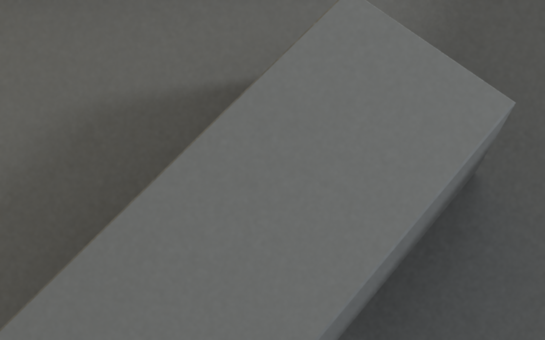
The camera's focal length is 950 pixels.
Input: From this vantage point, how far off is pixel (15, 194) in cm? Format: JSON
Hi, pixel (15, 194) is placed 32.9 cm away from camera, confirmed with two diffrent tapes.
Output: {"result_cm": 32.9}
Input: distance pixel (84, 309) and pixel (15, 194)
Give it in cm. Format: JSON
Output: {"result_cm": 8.3}
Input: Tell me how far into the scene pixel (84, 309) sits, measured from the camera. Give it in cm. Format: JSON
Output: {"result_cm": 26.1}
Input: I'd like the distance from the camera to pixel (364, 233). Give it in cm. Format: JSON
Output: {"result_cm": 27.9}
